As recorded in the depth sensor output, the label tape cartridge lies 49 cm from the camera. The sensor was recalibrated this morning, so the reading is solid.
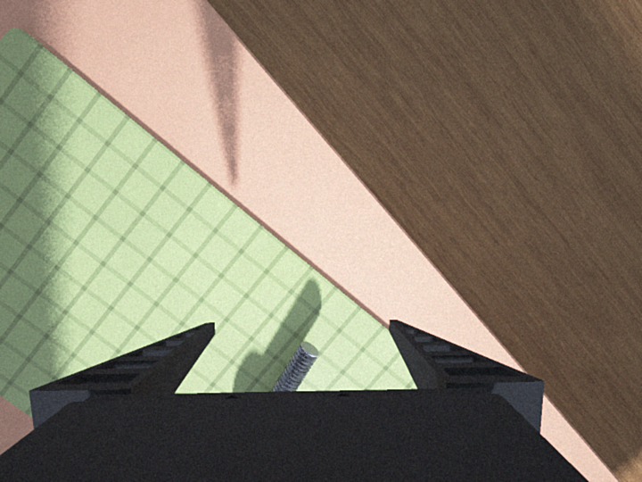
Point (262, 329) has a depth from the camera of 20.3 cm.
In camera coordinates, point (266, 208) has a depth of 19.6 cm.
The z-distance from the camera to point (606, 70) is 88.5 cm.
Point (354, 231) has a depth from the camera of 19.9 cm.
